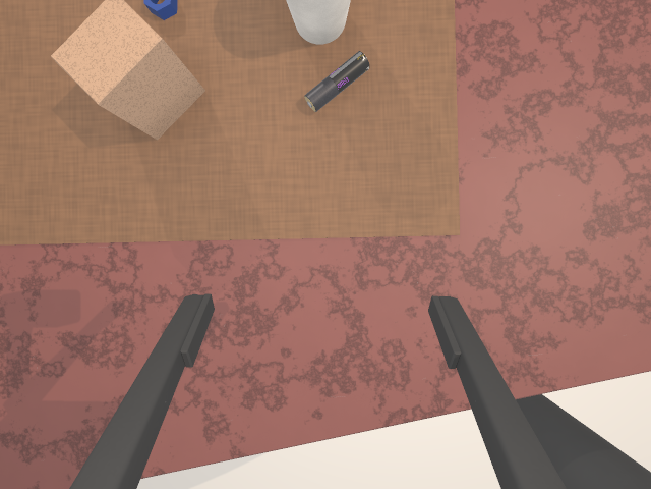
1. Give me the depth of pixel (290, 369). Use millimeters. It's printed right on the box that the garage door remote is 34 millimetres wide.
328 millimetres.
